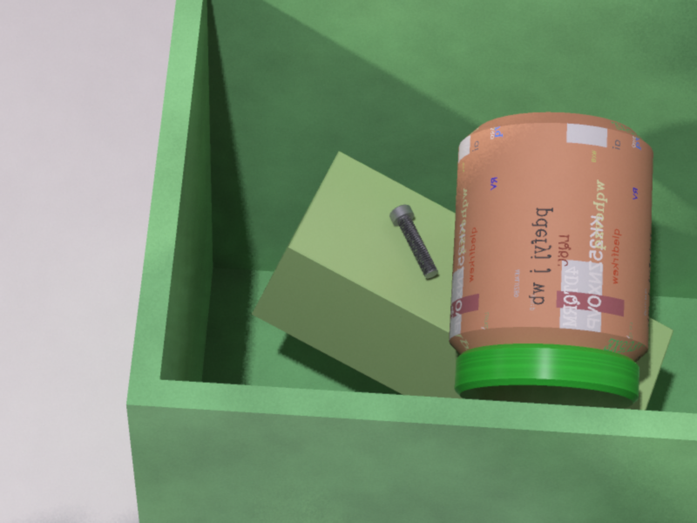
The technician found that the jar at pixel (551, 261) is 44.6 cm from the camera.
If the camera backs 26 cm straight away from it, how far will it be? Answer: That would be 70.6 cm.
